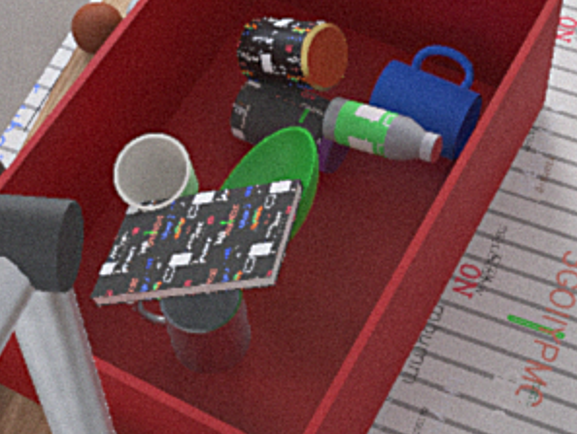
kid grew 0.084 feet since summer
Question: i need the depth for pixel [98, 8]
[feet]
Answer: roughly 5.2 feet

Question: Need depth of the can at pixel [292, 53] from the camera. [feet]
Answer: roughly 4.6 feet

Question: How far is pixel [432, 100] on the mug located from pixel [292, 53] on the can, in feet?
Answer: roughly 0.6 feet

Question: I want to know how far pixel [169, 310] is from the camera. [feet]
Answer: roughly 4.6 feet

